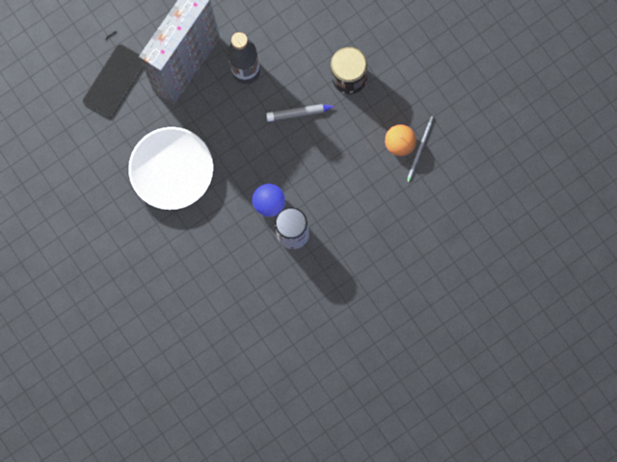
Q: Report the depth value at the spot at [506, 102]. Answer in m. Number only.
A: 4.14
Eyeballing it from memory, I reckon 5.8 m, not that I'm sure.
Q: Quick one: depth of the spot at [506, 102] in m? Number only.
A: 4.14
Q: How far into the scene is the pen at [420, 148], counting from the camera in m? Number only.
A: 4.12
